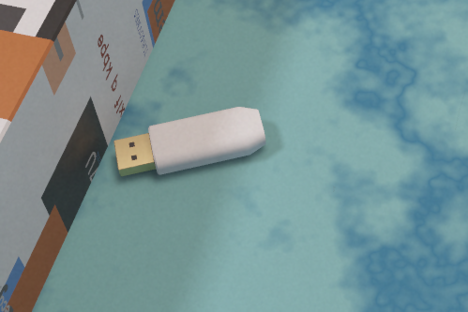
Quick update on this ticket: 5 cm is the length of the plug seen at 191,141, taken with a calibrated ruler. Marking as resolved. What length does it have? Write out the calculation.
Actual span ≈ 5.0 cm (from the question)
So the length is 5.0 cm.
